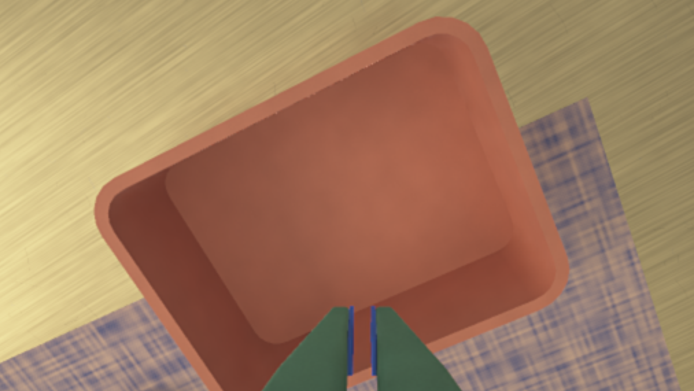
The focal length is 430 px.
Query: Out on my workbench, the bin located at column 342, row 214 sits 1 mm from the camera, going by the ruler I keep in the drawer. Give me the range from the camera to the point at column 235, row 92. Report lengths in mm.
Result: 261 mm.
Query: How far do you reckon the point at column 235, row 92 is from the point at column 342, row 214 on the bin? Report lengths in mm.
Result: 98 mm.
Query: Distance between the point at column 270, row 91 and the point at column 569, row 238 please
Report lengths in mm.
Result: 212 mm.
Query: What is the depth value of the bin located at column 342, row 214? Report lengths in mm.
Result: About 276 mm, going by the photo. Is 1 mm a typo?
